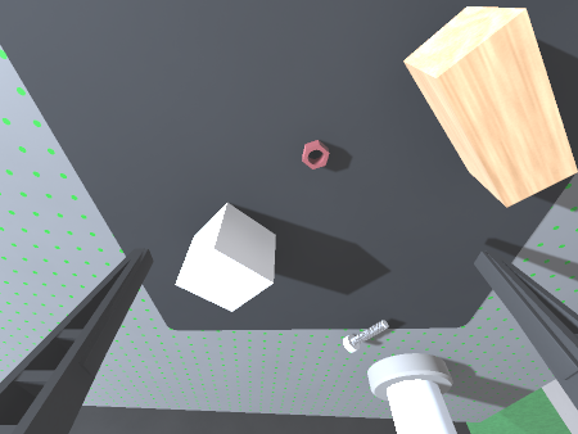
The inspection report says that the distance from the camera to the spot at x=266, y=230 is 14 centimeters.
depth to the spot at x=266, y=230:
14 centimeters
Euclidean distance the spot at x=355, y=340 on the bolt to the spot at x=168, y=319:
13.8 centimeters
